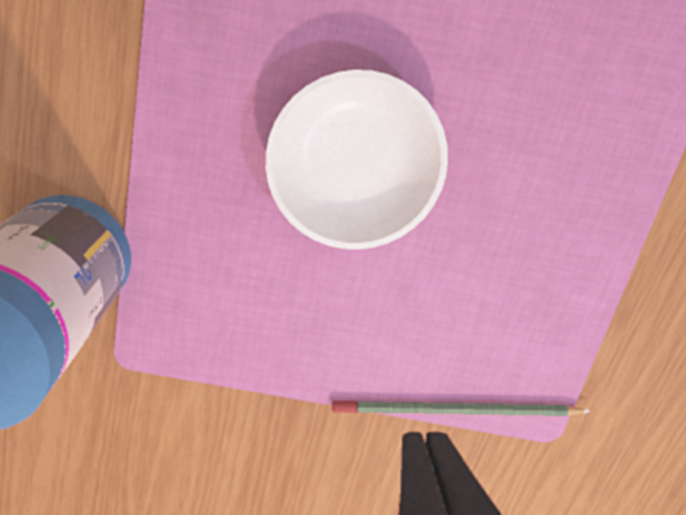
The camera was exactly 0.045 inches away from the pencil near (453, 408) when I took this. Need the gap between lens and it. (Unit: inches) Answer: That 0.045 inches doesn't fit this picture. I'd estimate 14.2 inches.
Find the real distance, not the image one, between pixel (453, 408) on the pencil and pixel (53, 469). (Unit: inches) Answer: Somewhere around 9.9 inches.
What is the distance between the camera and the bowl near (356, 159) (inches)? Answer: It's 12.1 inches away.
